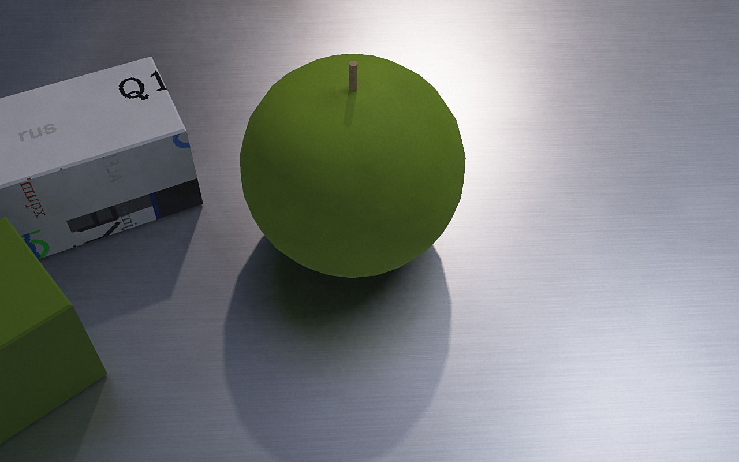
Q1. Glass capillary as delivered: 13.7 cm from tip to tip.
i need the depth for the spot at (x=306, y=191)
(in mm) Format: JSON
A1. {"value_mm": 241}

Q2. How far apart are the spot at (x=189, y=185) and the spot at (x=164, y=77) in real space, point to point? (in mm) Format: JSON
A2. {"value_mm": 77}

